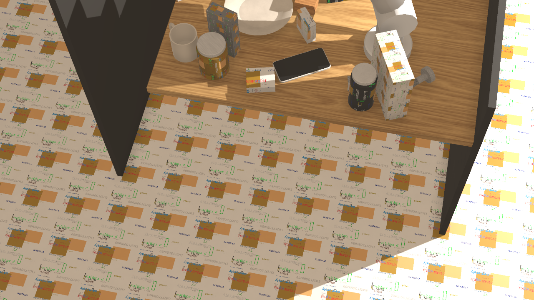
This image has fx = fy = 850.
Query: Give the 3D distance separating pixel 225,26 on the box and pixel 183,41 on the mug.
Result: 20 centimeters.
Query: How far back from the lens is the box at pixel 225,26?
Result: 238 centimeters.
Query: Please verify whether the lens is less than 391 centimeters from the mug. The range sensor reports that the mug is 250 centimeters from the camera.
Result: Yep.
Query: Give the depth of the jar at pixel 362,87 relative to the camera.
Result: 226 centimeters.
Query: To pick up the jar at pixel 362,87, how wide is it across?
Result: 7 centimeters.
